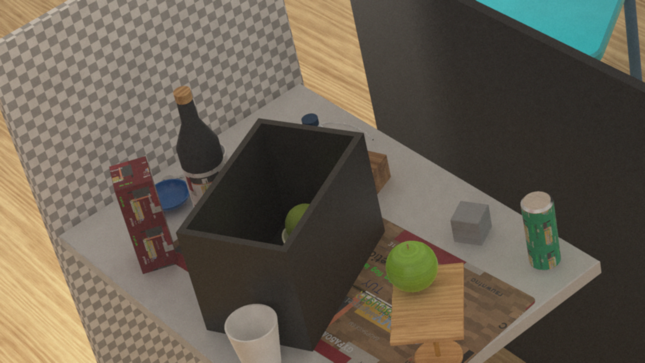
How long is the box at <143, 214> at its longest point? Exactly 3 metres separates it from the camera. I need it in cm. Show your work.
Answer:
Distance ≈ 300.0 cm (your figure)
Endpoints: (126, 161), (160, 268)
Size in the image = √((160 − 126)² + (268 − 161)²) = 112 px
Focal length ≈ 1720 px
Actual size = distance × size in the image ÷ focal length = 300.0 × 112 ÷ 1720 = 19.5 cm
